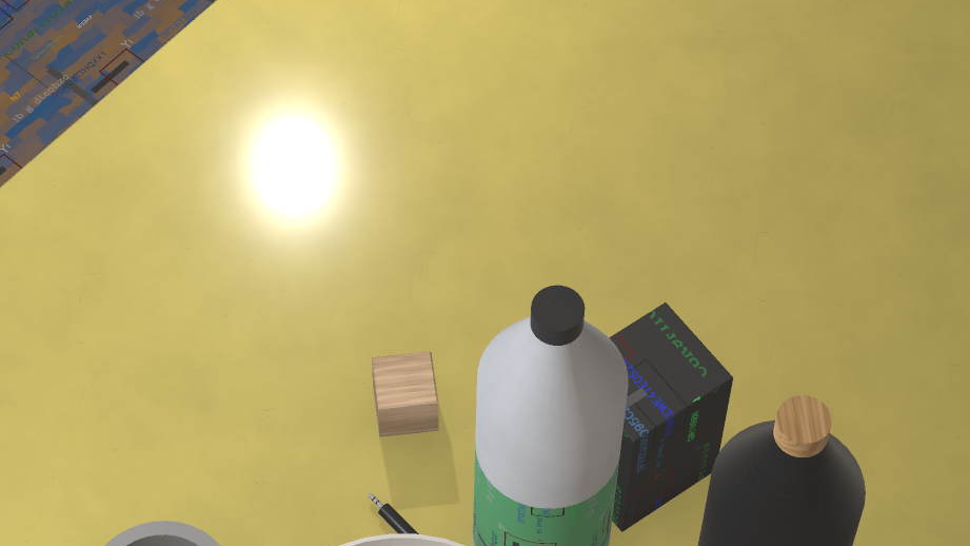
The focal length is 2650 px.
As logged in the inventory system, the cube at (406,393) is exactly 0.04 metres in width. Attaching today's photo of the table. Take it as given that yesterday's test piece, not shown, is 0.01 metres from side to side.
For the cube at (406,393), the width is 0.04 metres.
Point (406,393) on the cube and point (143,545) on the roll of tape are 0.2 metres apart.
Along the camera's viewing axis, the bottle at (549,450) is 1.5 metres out.
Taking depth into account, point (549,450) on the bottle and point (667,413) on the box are 0.15 metres apart.
